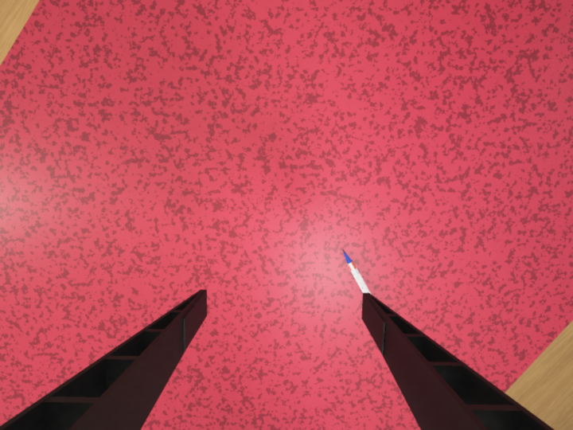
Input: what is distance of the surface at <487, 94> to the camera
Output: approximately 25.5 centimeters
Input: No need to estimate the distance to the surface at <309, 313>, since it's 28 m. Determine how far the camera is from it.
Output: I think there's been a mix-up: it looks like 28 centimeters, not 28 m.
